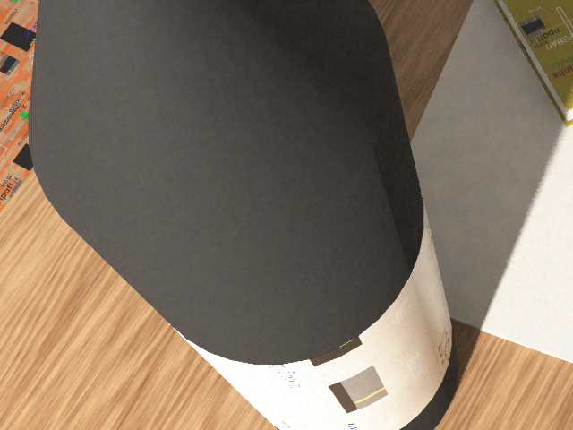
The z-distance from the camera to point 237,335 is 264 millimetres.
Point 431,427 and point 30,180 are 243 millimetres apart.
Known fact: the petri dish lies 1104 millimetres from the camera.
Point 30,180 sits 524 millimetres from the camera.
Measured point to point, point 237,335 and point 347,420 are 103 millimetres apart.
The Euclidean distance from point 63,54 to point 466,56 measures 329 millimetres.
